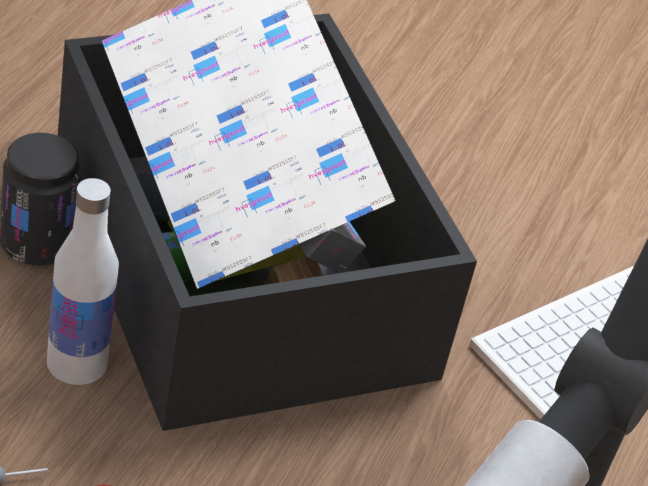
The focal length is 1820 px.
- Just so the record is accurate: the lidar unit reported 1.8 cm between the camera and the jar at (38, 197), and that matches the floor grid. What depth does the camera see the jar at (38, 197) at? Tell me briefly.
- 1.8 cm can't be right. It looks like about 1.8 m.
